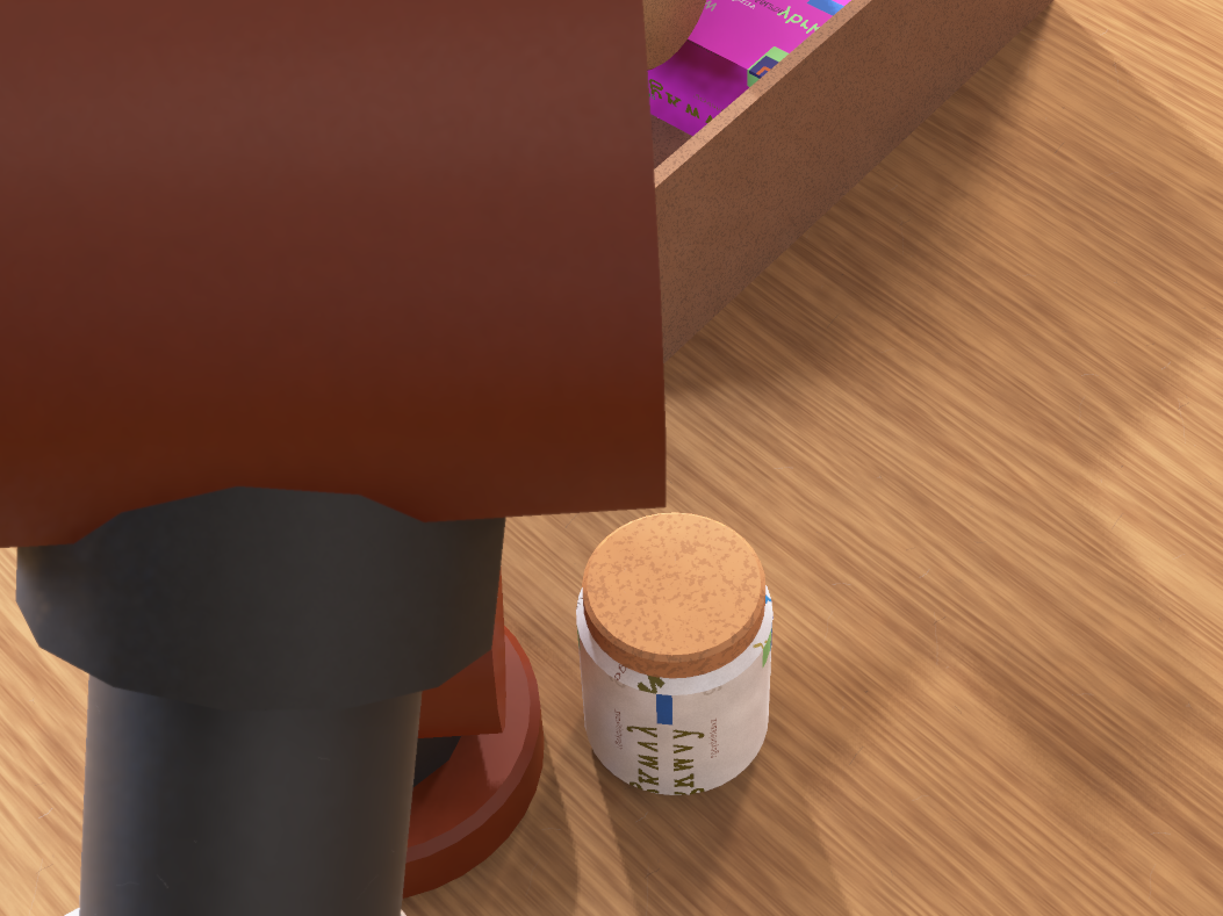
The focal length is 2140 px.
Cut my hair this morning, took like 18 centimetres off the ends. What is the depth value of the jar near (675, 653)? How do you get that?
True size ≈ 7.4 cm
Edges: (580, 654), (770, 654)
Apparent size = 770 − 580 = 190 px
Depth = focal length × true size / apparent size = 2140 × 7.4 / 190 = 83.3 cm
